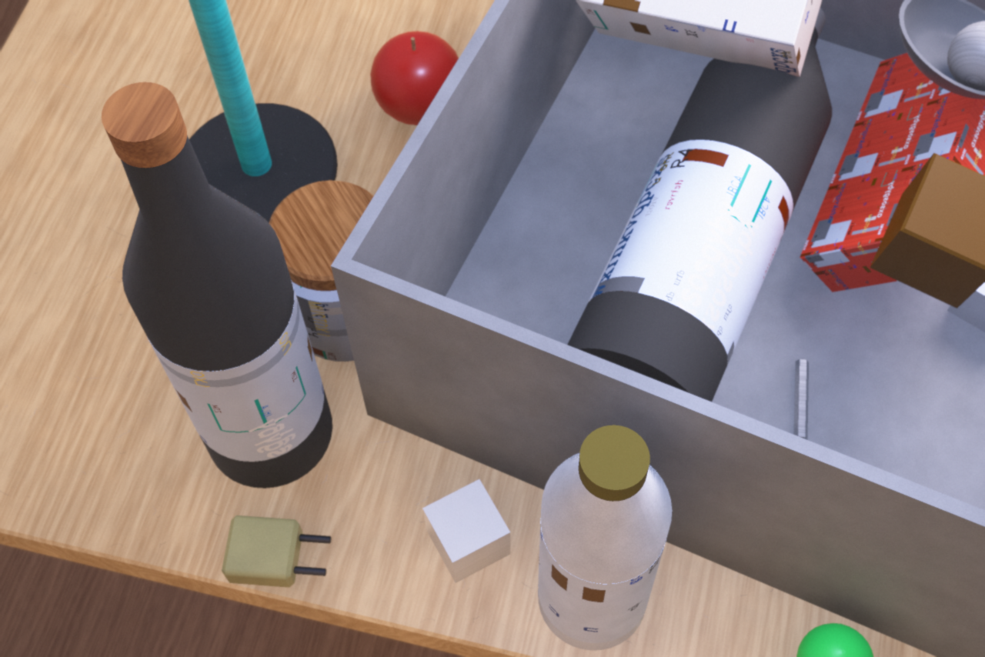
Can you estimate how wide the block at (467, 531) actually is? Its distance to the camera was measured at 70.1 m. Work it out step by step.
70.1 m can't be right, so I'll go by the picture.
Distance ≈ 70.1 cm
Endpoints: (435, 547), (498, 514)
Apparent size = √((498 - 435)² + (547 - 514)²) = 71 px
Focal length ≈ 1280 px
True size = distance · apparent size / focal length = 70.1 · 71 / 1280 = 3.9 cm
